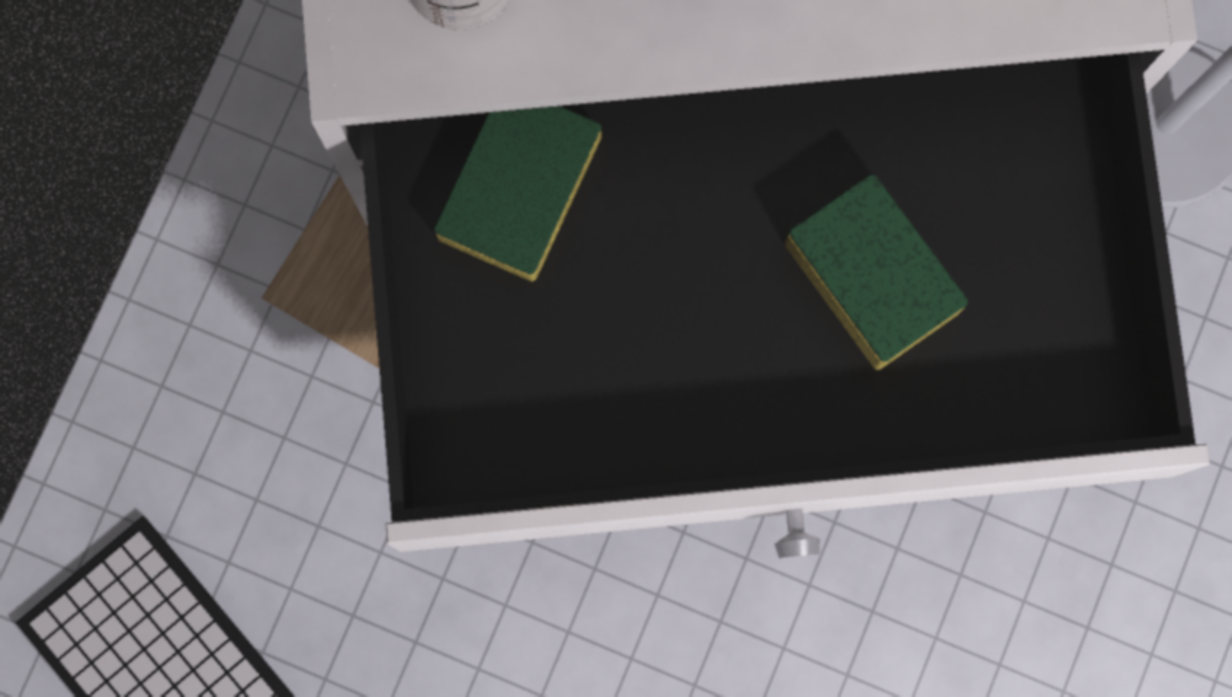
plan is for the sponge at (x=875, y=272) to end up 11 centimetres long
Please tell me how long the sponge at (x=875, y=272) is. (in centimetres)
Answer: 10 centimetres
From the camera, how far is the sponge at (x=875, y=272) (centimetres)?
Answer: 122 centimetres
